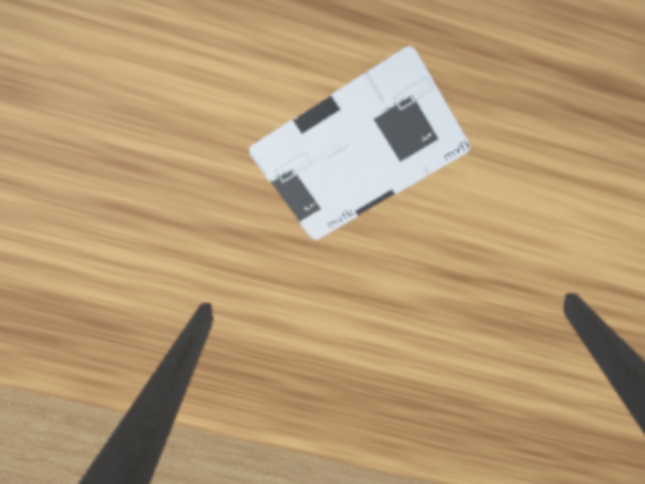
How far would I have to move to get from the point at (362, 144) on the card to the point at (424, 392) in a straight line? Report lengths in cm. roughly 14 cm
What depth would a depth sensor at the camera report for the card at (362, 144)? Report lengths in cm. roughly 23 cm
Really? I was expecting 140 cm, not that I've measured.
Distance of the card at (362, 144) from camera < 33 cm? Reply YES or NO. YES
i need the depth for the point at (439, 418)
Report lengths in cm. roughly 30 cm
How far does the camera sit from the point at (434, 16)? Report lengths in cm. roughly 21 cm
